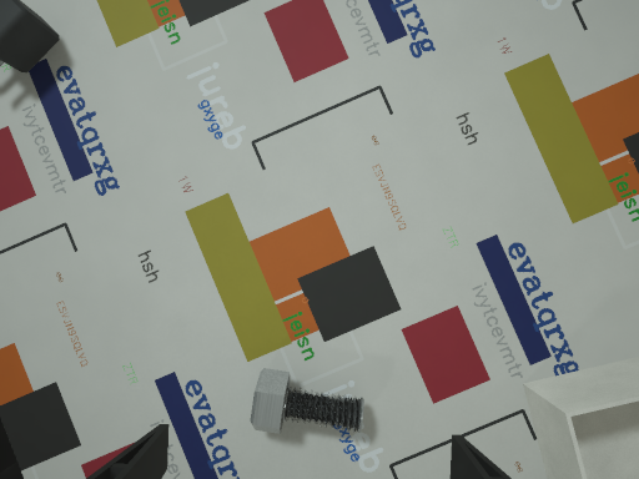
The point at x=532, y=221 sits 0.276 meters from the camera.
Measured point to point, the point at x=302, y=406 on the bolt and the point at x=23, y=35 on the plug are 0.268 meters apart.
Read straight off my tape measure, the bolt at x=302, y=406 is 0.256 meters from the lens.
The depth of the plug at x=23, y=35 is 0.265 meters.
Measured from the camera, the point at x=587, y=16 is 0.279 meters away.
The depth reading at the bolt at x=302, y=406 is 0.256 meters.
